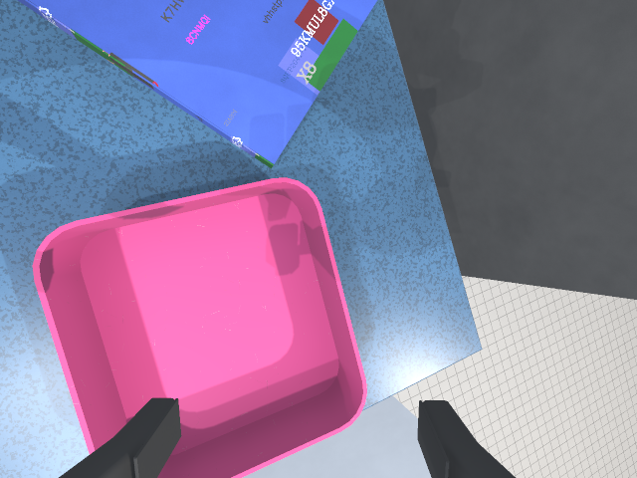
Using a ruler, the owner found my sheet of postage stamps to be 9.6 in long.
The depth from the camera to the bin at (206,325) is 9 in.
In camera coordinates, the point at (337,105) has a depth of 10.3 in.
